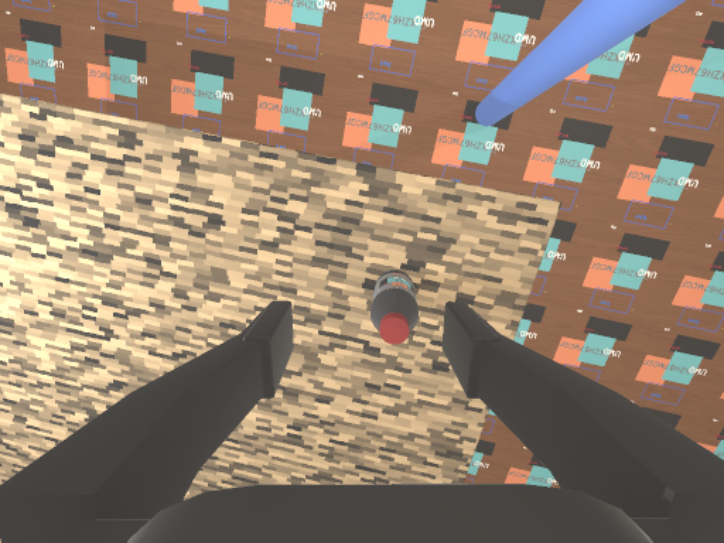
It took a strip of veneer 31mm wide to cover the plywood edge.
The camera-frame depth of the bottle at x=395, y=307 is 343mm.
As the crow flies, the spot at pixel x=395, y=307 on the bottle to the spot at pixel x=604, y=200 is 1241mm.
